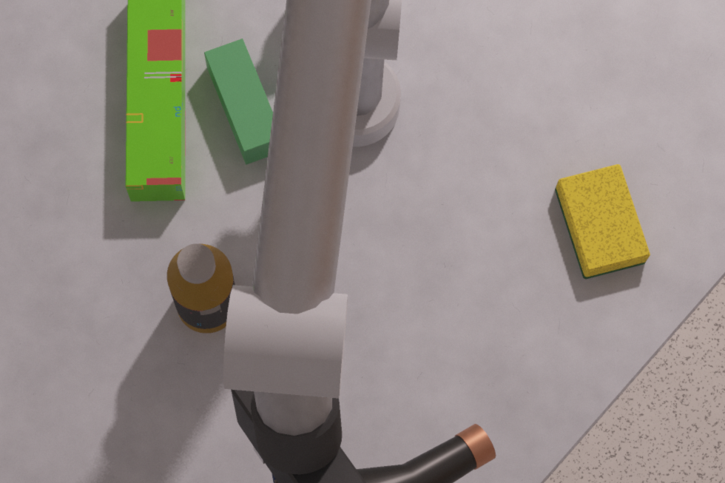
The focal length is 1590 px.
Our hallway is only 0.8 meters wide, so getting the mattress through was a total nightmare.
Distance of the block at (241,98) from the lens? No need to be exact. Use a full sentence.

Relative to the camera, the block at (241,98) sits at a depth of 1.4 meters.

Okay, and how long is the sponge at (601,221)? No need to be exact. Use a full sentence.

The true length of the sponge at (601,221), not its pixel size, is 0.1 meters.

